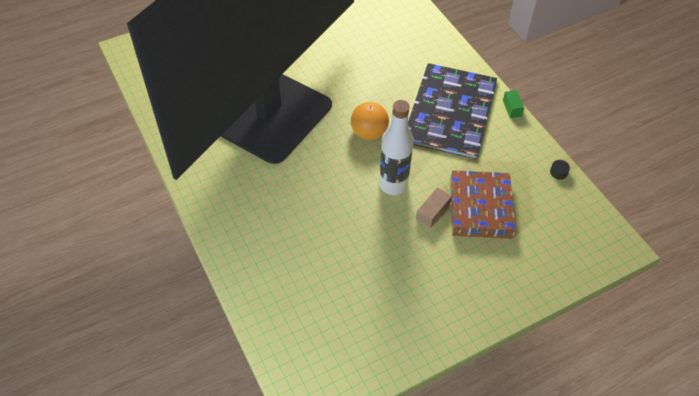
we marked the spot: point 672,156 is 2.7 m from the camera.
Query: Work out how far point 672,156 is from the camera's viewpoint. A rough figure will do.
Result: 2.7 m.
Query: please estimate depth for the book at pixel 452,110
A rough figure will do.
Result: 1.6 m.
